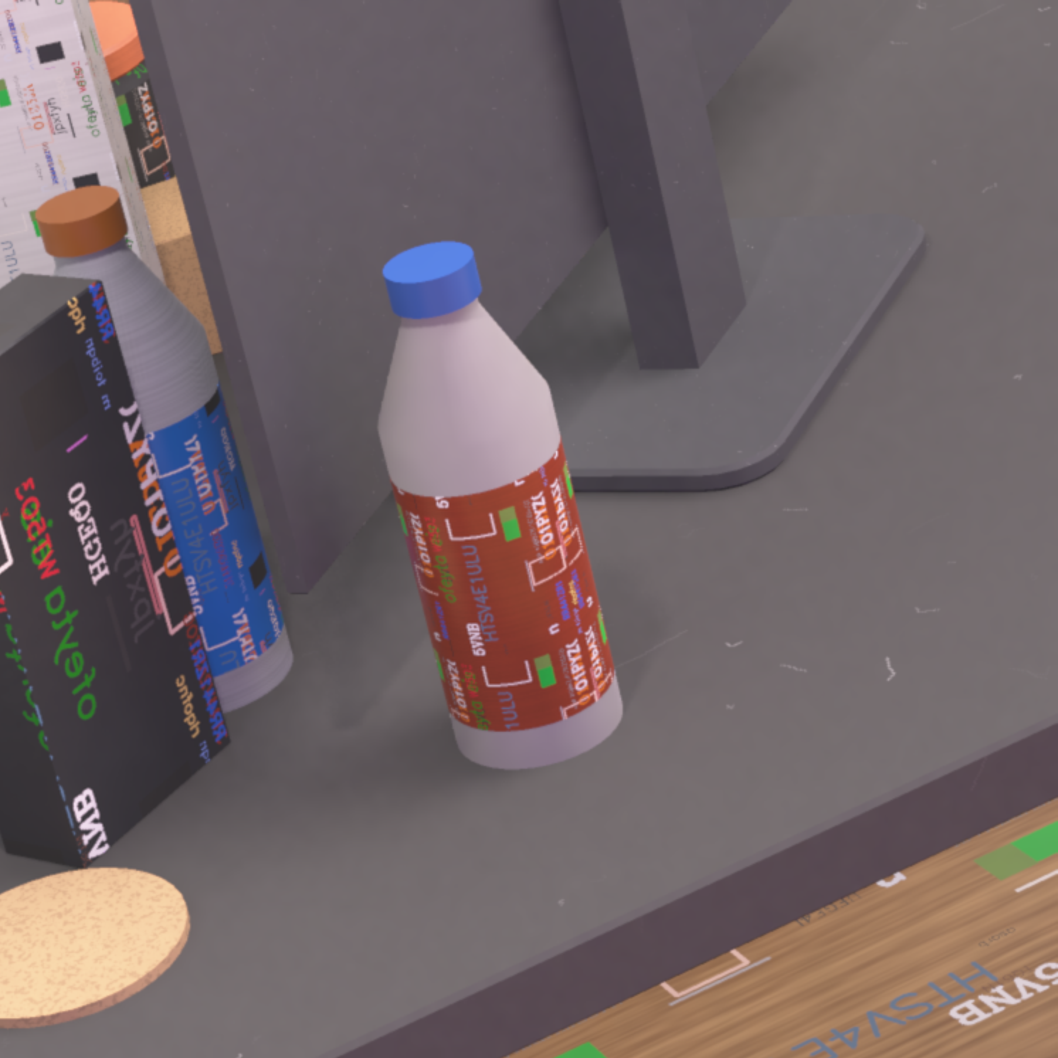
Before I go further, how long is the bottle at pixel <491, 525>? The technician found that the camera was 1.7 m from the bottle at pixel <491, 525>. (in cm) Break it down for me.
Distance from the camera = 170.0 cm (your figure)
Edges: (424, 246), (549, 763)
Size in the image = √((549 − 424)² + (763 − 246)²) = 532 px
Focal length ≈ 4270 px
Real size = distance from the camera × size in the image ÷ focal length = 170.0 × 532 ÷ 4270 = 21.2 cm
